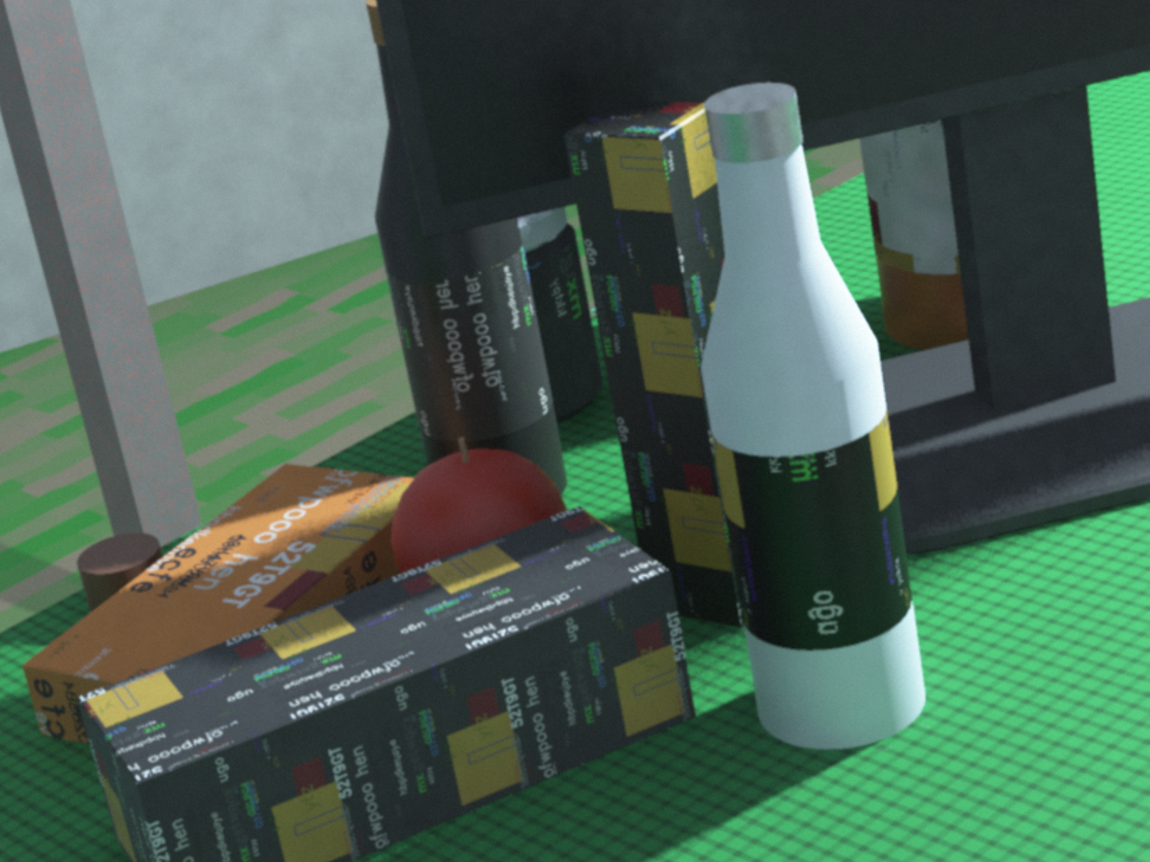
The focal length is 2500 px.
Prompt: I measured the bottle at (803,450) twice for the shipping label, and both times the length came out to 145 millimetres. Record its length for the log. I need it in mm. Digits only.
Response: 145

